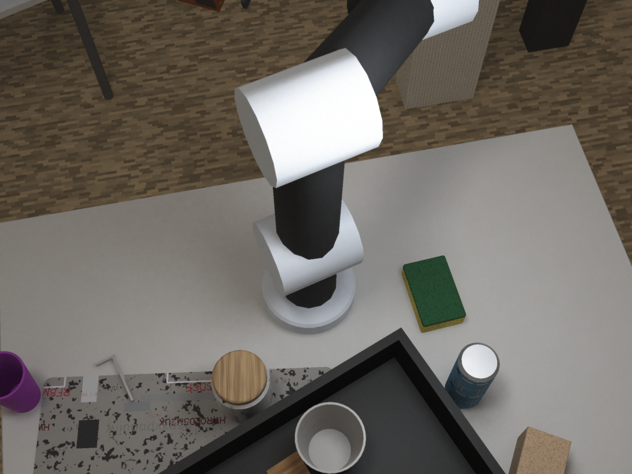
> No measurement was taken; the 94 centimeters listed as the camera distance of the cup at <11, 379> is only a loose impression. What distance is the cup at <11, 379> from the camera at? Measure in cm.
Maybe 112.8 centimeters.
